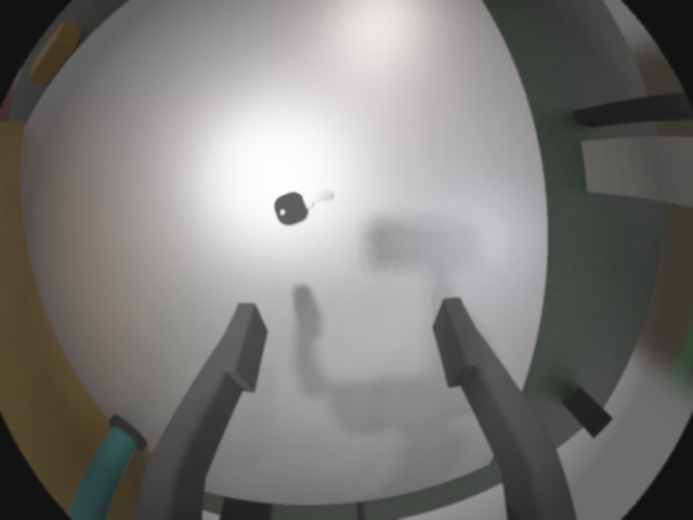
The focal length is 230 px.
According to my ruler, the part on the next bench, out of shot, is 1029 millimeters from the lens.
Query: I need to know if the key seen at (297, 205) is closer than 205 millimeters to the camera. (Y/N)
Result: Y
